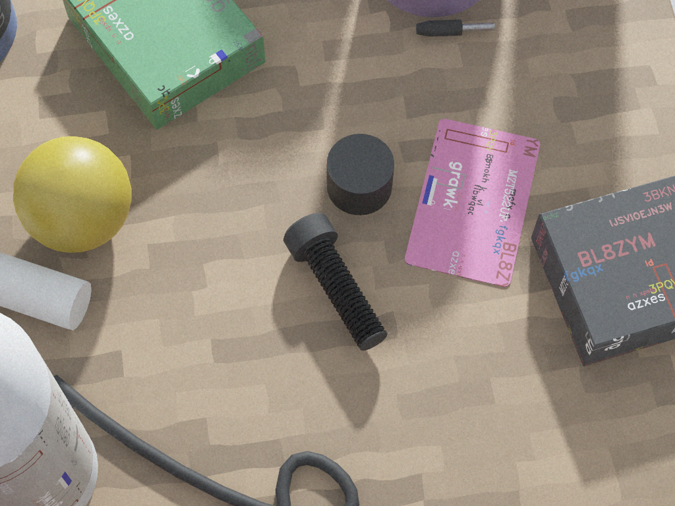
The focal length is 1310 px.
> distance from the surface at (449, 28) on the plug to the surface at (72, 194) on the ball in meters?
0.226 metres
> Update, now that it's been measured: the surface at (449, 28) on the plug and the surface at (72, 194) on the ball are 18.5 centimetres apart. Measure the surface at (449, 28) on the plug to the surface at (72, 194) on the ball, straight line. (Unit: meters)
0.185 metres
